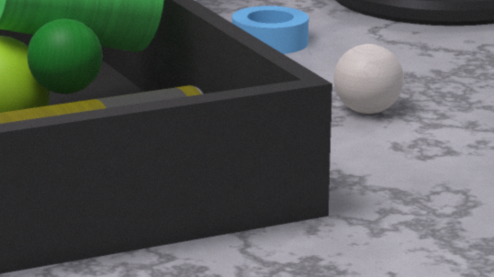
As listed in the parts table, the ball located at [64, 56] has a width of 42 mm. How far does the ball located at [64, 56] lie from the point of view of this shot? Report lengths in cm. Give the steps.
True size = 4.2 cm (as stated)
Edges: (28, 56), (102, 56)
Size in the image = 102 - 28 = 74 px
Focal length ~ 1870 px
Depth = focal length * true size / size in the image = 1870 * 4.2 / 74 = 106.1 cm
